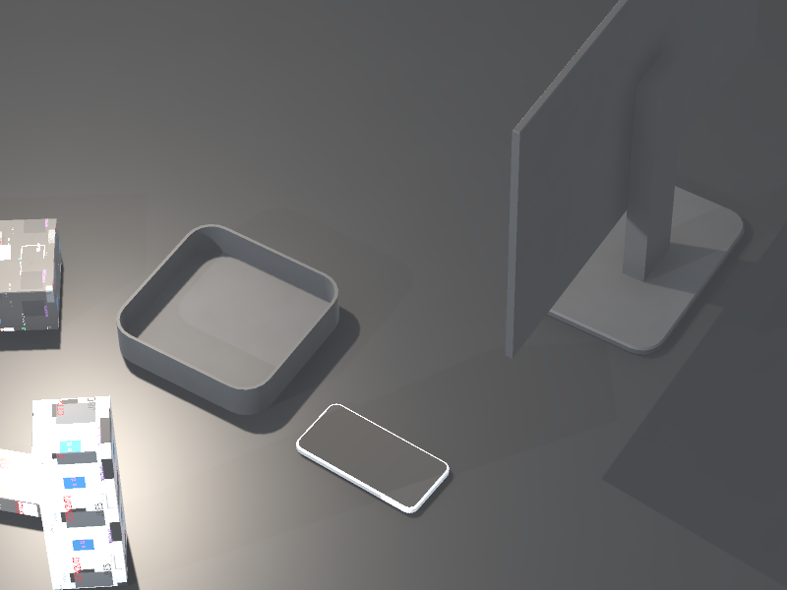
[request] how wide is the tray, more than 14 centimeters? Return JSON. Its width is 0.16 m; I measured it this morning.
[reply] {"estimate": true}
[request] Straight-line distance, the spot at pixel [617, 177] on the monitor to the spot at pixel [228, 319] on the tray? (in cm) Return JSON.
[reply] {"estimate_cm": 36}
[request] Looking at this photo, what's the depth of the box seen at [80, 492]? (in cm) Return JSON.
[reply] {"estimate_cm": 240}
